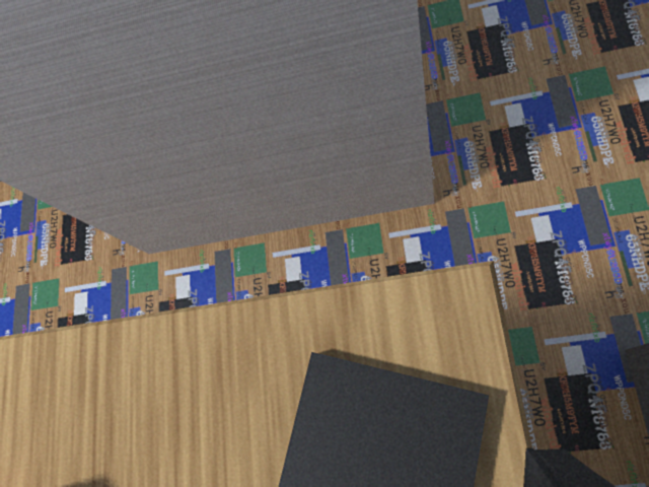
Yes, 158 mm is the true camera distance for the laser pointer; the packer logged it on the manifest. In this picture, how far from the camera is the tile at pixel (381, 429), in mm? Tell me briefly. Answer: I'd say 181 mm.
